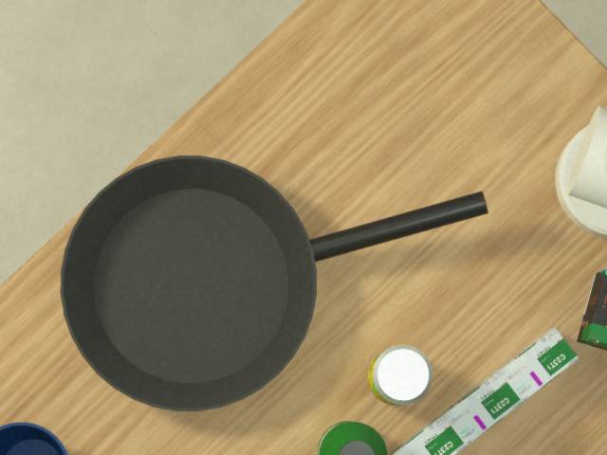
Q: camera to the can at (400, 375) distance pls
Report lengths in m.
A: 1.7 m
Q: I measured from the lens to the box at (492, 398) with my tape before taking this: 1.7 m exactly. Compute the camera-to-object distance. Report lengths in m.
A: 1.7 m
